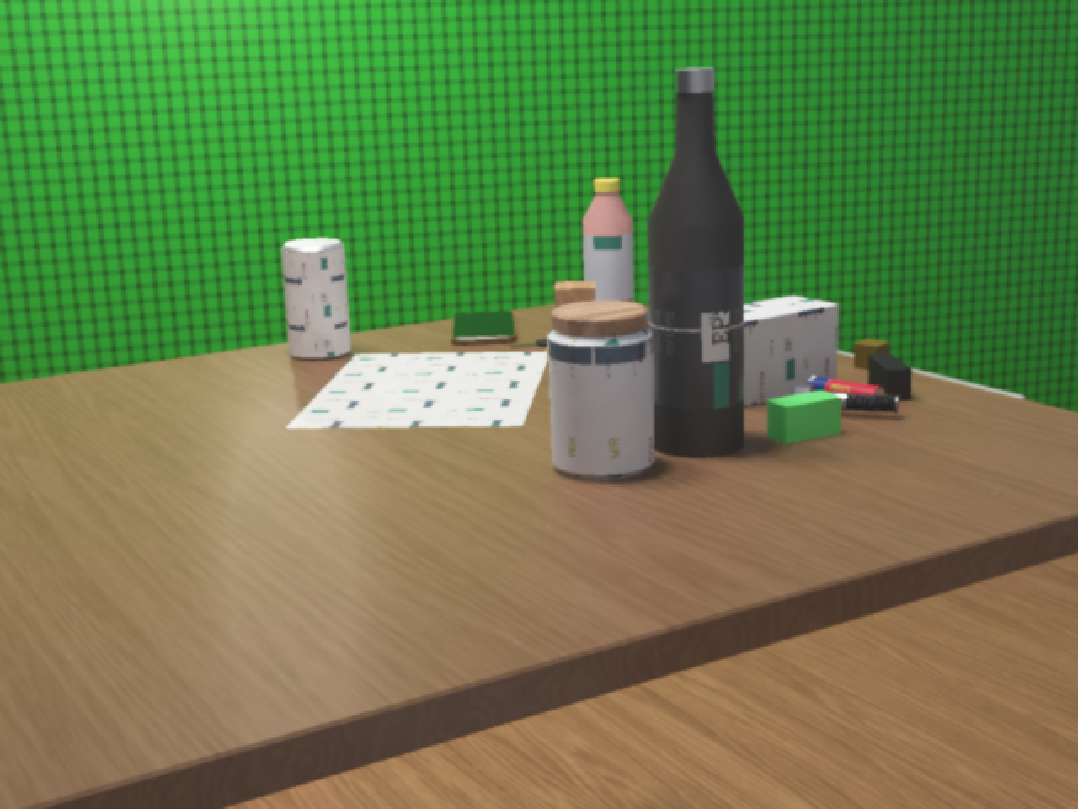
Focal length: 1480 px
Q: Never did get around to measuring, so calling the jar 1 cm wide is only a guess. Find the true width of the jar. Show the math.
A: Distance from the camera ≈ 112.6 cm
Edge pixels: (551, 390), (652, 390)
Span in the image = 652 - 551 = 101 px
Physical span = distance from the camera * span in the image / focal length = 112.6 * 101 / 1480 = 7.7 cm
